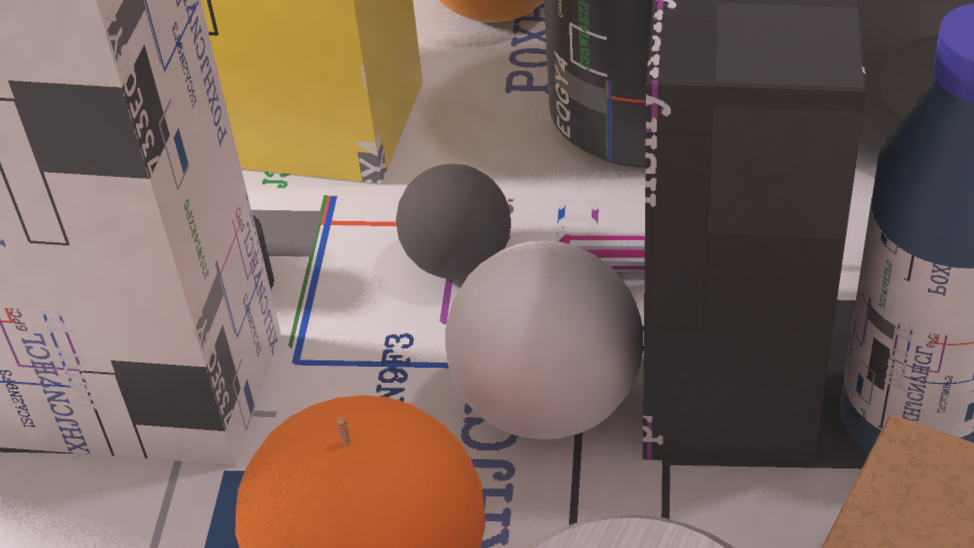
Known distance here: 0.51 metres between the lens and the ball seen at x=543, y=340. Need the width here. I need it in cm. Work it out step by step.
Depth = 51.0 cm (given)
Edges: (445, 347), (642, 332)
Span in pixels = sqrt((642 - 445)^2 + (347 - 332)^2) = 198 px
Focal length ≈ 1540 px
True span = depth * span in pixels / focal length = 51.0 * 198 / 1540 = 6.6 cm
